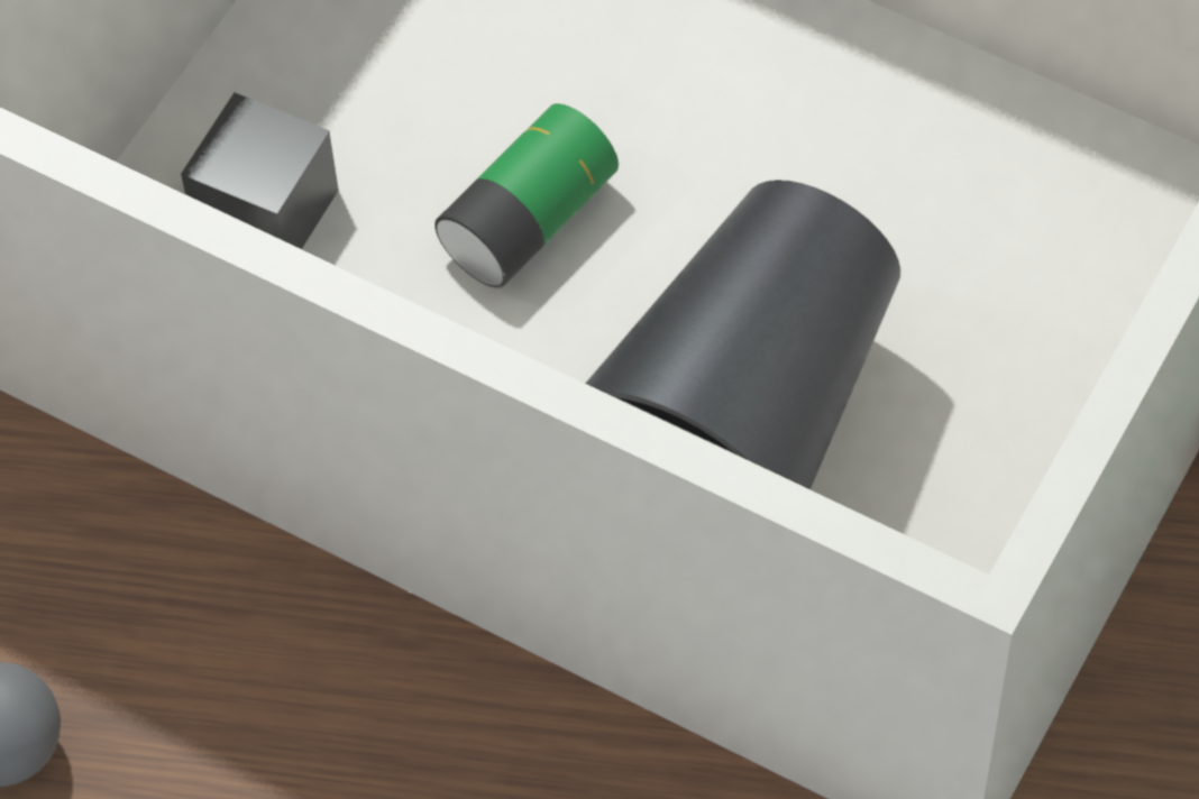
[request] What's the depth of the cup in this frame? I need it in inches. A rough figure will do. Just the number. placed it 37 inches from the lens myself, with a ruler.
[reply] 37
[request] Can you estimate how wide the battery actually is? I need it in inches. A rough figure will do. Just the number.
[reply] 1
